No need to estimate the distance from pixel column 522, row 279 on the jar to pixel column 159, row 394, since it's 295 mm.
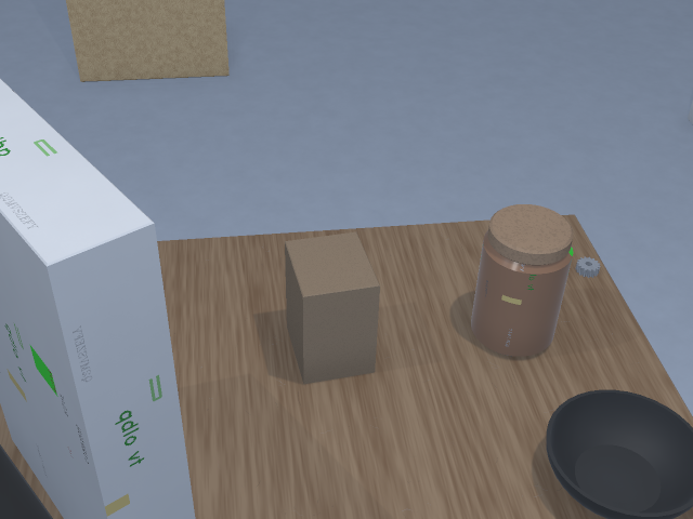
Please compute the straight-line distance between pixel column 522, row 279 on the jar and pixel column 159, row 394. 295 mm
